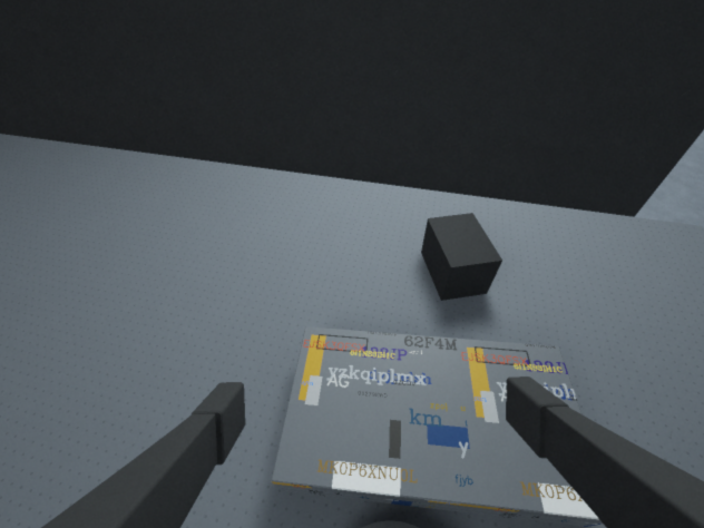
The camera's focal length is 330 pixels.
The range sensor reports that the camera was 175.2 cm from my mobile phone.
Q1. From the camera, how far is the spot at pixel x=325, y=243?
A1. around 46.5 cm

